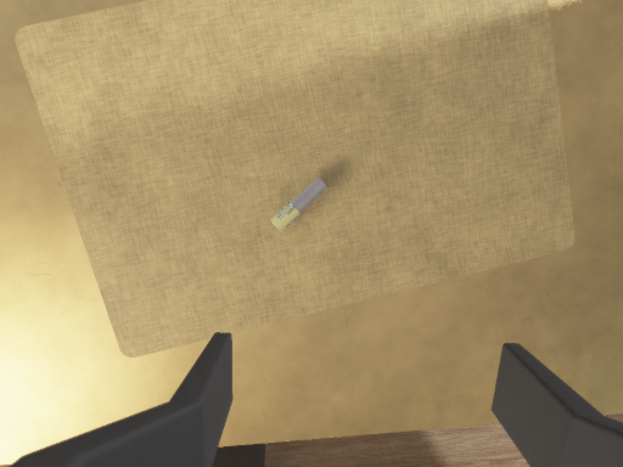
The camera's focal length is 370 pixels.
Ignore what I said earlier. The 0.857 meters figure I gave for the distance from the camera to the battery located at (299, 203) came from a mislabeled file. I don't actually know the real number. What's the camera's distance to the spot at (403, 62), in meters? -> 0.367
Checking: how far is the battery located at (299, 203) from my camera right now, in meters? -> 0.362
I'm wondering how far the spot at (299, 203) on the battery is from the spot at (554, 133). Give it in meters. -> 0.282
